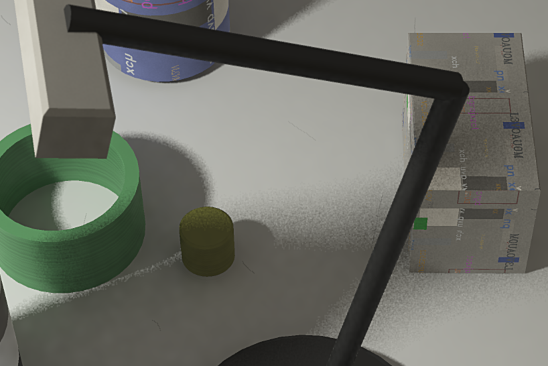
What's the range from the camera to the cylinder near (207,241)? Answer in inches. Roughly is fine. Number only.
34
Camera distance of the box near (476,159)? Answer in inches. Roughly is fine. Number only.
33
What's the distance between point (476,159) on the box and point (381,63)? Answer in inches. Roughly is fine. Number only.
10
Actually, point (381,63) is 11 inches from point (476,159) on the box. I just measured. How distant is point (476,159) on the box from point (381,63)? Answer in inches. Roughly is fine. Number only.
11
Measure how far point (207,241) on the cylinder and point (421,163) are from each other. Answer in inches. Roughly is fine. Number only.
11
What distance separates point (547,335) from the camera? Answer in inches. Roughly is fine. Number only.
37
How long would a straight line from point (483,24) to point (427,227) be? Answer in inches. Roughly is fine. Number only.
9
